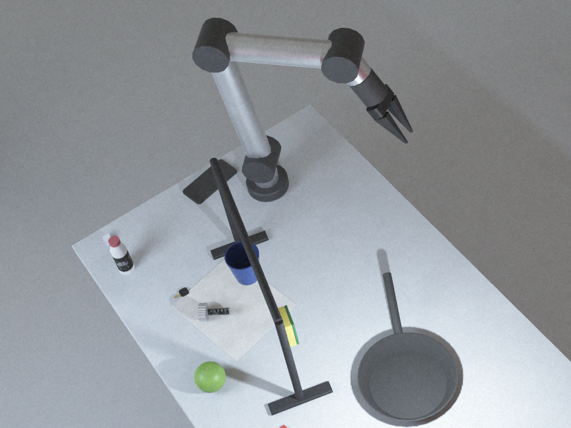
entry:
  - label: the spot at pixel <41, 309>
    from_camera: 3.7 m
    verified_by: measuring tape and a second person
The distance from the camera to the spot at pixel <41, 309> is 3.7 m.
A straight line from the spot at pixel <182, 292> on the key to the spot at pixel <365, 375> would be 0.6 m long.
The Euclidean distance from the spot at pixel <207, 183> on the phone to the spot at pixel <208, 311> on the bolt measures 0.5 m.
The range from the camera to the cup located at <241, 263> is 2.5 m.
